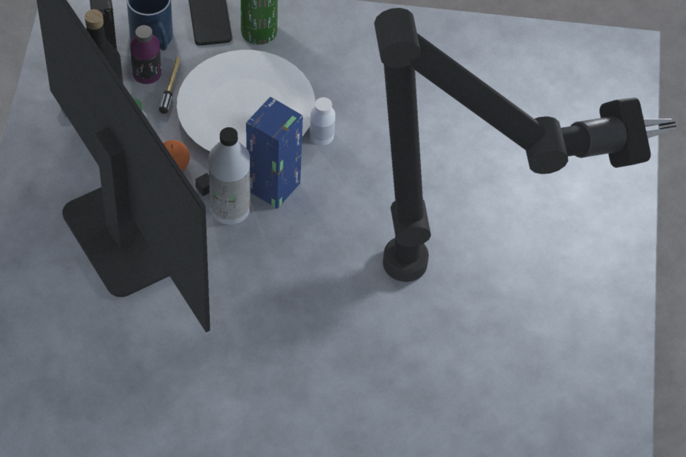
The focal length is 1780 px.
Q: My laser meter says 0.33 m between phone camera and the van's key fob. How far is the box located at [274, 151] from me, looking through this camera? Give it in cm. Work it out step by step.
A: Actual size ≈ 9.2 cm
Edge pixels: (249, 151), (301, 153)
Apparent size = sqrt((301 - 249)^2 + (153 - 151)^2) = 52 px
Distance = focal length * actual size / apparent size = 1780 * 9.2 / 52 = 314.9 cm
